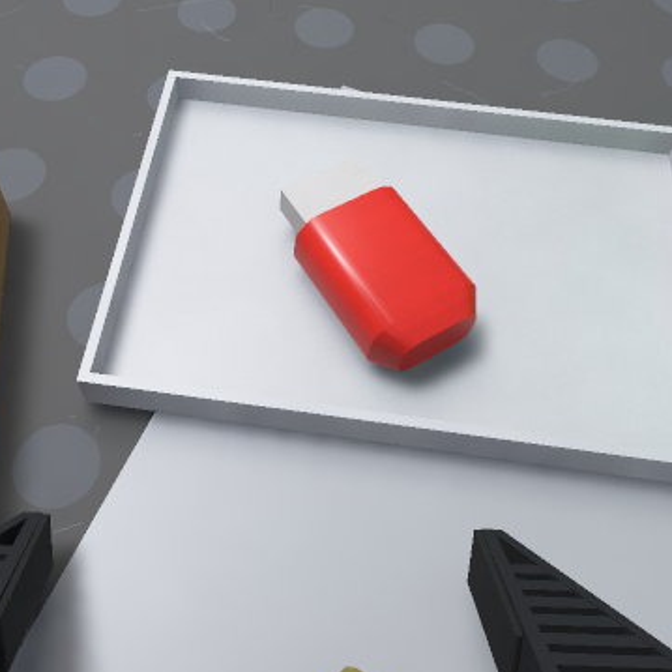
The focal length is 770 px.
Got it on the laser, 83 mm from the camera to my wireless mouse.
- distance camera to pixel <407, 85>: 237 mm.
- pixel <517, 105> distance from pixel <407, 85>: 34 mm.
